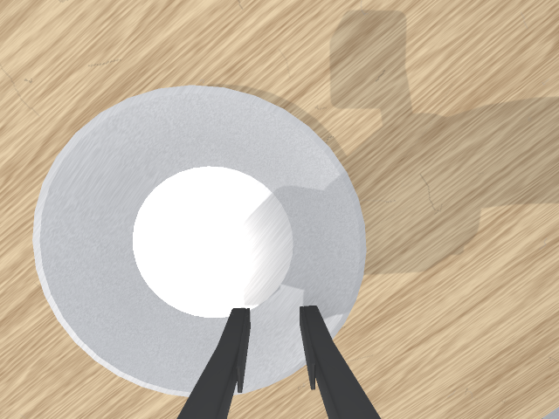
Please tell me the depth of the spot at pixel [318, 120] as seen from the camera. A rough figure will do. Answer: 0.13 m
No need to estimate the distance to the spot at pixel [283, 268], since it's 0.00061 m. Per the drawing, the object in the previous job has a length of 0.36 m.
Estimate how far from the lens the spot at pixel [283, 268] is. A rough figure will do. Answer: Roughly 0.14 m. The 0.00061 m figure must have the wrong number or unit.
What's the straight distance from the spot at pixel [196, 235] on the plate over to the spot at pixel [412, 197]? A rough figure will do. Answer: 0.12 m
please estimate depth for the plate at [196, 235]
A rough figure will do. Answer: 0.14 m
